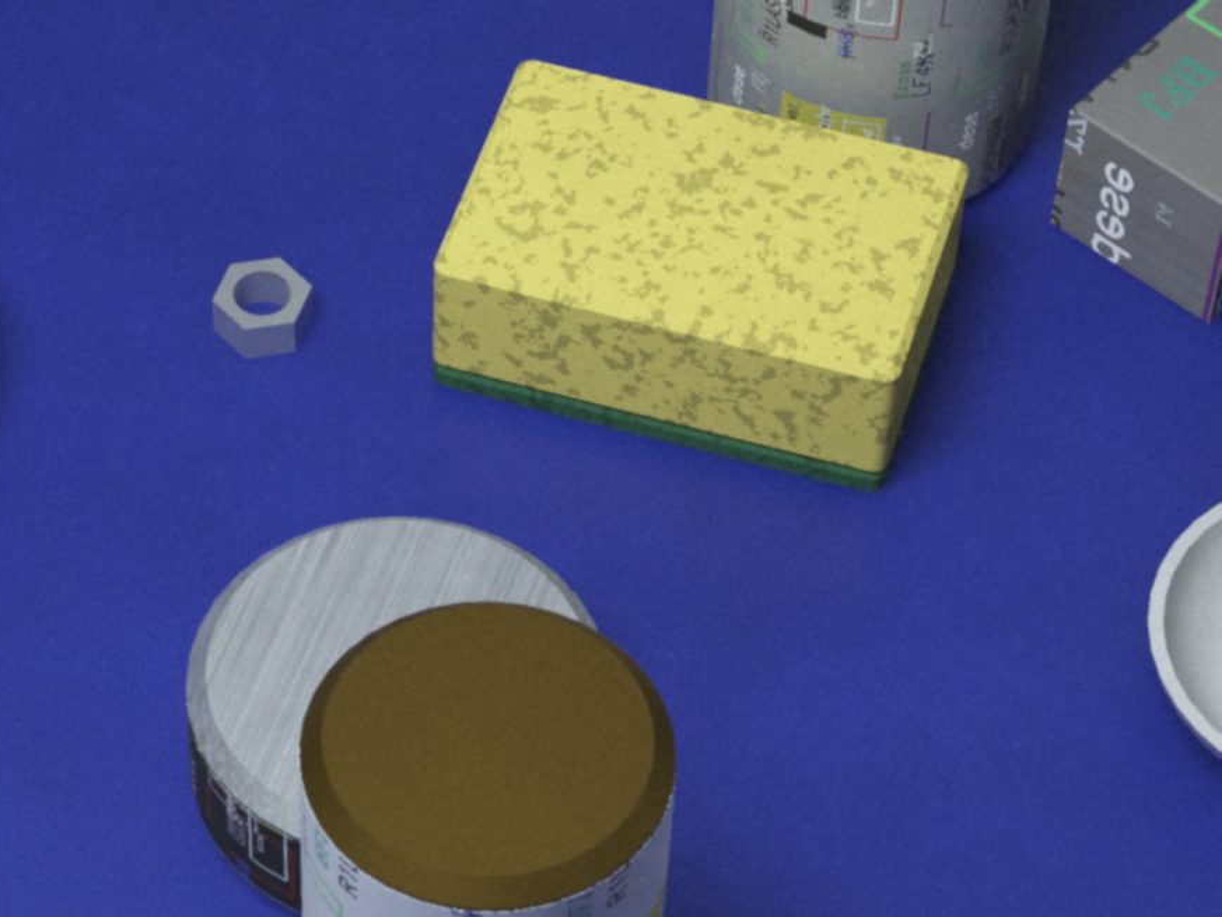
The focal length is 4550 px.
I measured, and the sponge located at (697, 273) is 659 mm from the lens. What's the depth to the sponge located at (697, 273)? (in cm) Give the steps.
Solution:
Distance = 65.9 cm (as stated)
Answer: 65.9 cm
